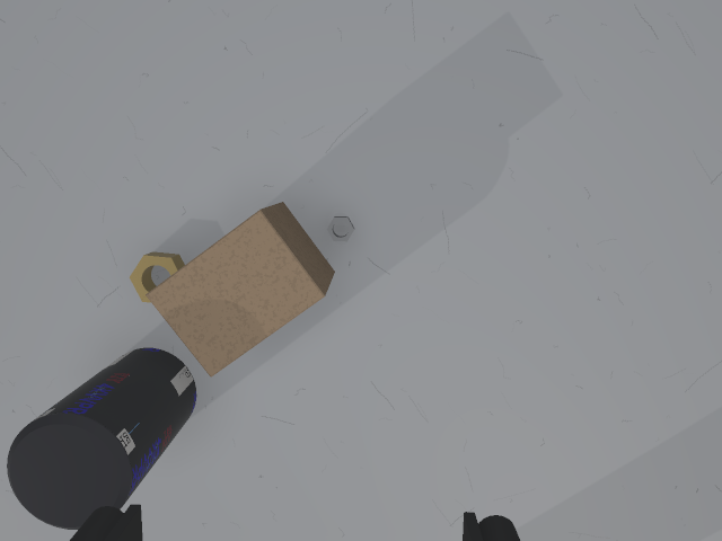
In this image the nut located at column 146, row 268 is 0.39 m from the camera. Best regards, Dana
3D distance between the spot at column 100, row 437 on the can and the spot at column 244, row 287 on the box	0.105 m
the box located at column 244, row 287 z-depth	0.324 m
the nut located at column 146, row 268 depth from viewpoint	0.39 m
